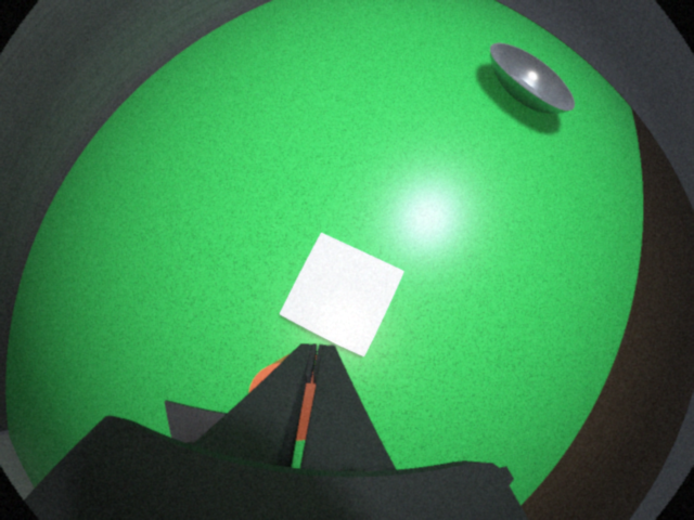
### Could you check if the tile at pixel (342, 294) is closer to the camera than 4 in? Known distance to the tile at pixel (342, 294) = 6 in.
no

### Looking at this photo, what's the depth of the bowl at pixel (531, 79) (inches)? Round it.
8

